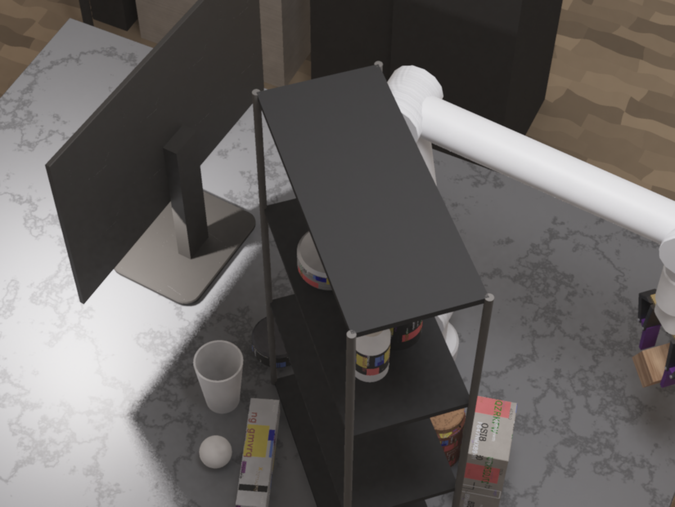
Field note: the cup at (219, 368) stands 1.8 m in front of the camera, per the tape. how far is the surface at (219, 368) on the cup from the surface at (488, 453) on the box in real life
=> 0.39 m
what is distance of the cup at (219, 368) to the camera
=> 1.8 m
